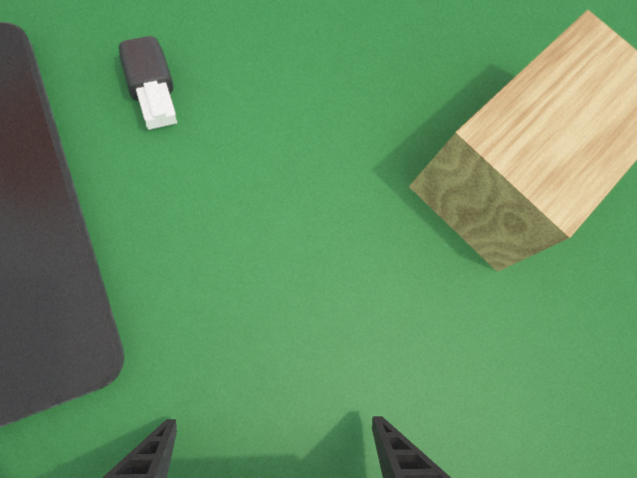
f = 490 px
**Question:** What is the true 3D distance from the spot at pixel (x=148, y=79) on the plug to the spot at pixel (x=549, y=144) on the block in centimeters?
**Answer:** 14.7 centimetres

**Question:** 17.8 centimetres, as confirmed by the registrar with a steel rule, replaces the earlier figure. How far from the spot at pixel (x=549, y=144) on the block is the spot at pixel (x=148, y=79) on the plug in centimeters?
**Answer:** 17.8 centimetres

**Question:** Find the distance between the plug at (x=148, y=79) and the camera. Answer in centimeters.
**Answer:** 22.6 centimetres

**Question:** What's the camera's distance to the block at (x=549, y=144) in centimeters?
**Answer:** 20.7 centimetres

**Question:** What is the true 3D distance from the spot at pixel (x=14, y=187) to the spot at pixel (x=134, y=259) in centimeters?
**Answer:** 5.9 centimetres

